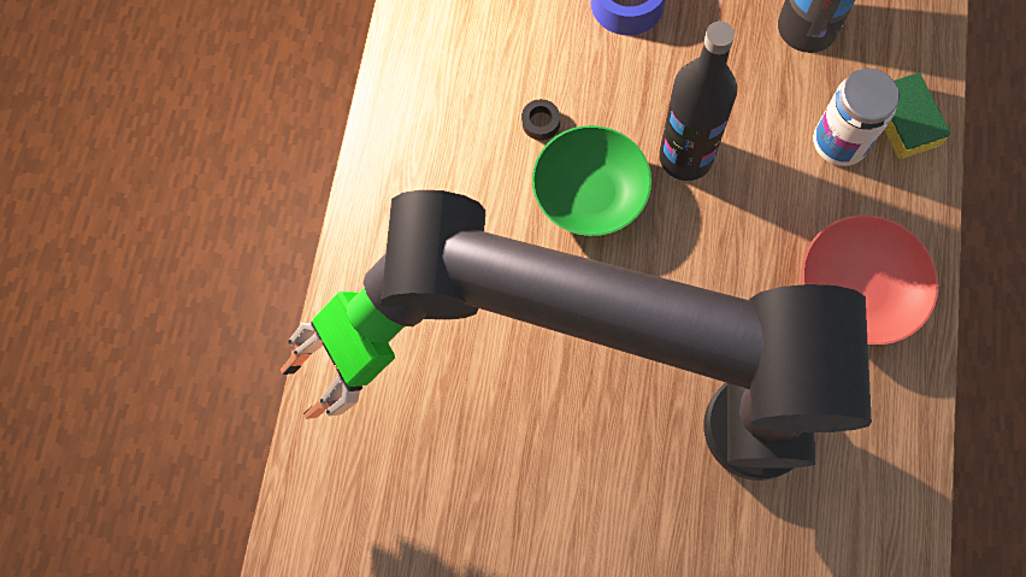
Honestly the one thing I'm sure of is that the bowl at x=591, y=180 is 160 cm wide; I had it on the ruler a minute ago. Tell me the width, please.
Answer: Roughly 157 mm. The 160 cm figure must have the wrong number or unit.
